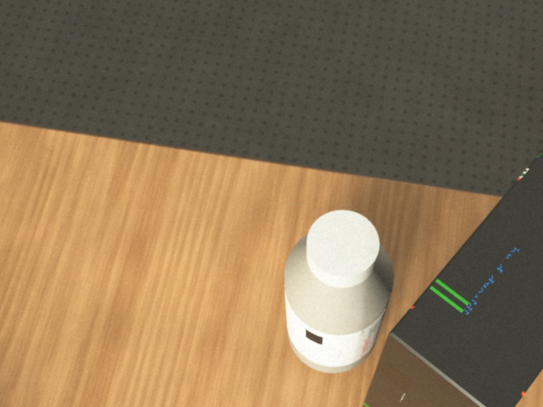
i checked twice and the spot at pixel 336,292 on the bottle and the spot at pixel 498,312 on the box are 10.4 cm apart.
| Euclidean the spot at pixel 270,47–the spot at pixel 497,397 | 140.5 cm |
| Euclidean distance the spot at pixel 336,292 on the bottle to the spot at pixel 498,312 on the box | 10.4 cm |
